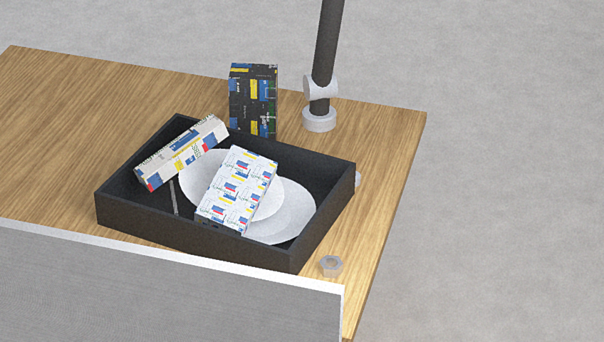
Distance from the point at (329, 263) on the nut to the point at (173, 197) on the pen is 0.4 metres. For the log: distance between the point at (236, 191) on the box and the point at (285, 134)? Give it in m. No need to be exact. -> 0.4 metres
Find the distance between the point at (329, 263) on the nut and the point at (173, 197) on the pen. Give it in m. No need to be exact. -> 0.4 metres
